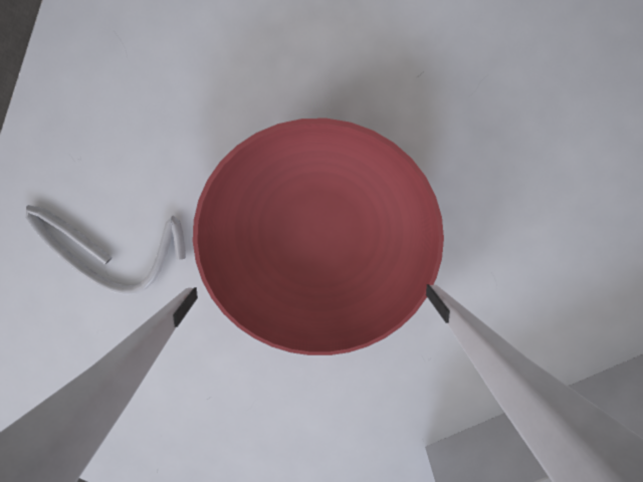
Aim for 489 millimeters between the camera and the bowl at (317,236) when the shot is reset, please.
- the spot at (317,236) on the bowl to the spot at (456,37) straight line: 152 millimeters.
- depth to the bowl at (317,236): 253 millimeters.
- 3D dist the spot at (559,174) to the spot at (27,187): 369 millimeters.
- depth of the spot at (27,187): 251 millimeters.
